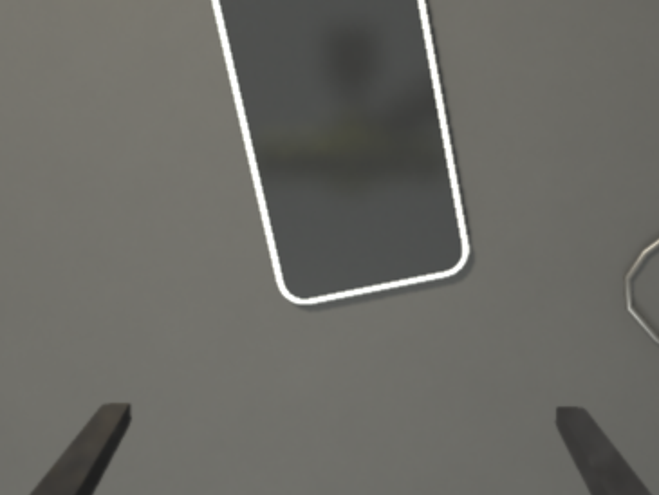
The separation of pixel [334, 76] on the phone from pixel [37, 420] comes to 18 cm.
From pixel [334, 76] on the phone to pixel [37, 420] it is 18 cm.
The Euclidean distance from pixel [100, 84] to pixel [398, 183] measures 12 cm.
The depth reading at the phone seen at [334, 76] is 34 cm.
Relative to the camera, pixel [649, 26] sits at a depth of 34 cm.
